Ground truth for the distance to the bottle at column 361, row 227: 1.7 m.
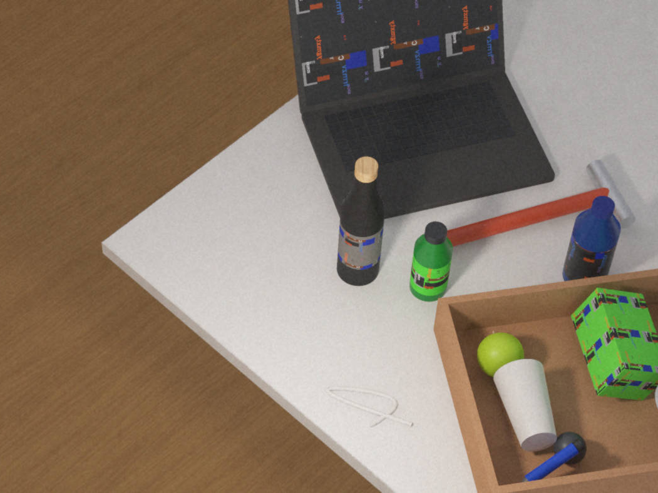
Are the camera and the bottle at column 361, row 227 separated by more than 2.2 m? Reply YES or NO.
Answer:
NO.
